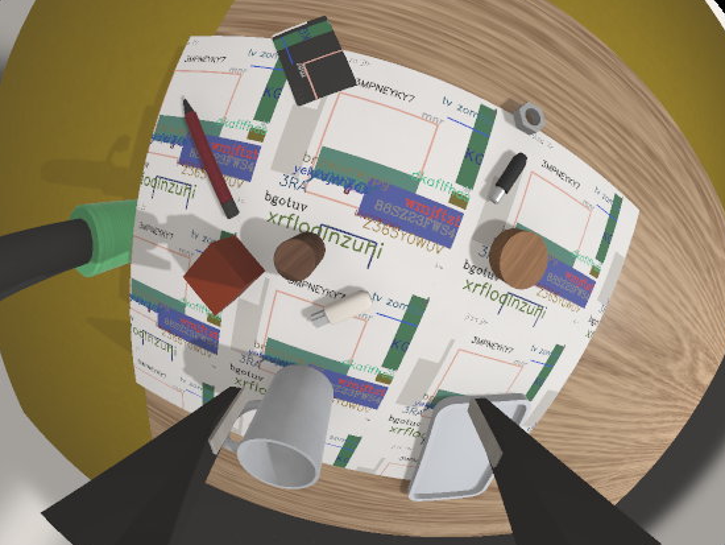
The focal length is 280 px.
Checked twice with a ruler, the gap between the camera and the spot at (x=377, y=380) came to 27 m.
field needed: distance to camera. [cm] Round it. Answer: It looks closer to 27 cm, so I'd double-check that 27 m.
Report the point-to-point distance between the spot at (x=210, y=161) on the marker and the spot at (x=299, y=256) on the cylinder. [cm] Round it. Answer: 12 cm
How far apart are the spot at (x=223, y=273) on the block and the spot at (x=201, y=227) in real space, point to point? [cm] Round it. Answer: 7 cm
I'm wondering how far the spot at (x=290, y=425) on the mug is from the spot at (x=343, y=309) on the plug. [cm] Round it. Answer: 10 cm
